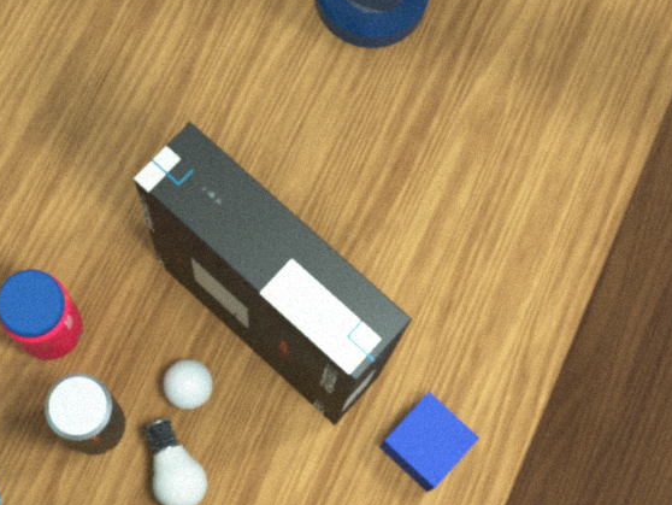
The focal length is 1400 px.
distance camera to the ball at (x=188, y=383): 121 cm
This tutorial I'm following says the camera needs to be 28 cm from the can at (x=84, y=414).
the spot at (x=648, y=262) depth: 204 cm
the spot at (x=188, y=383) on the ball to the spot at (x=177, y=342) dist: 6 cm
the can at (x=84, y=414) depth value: 111 cm
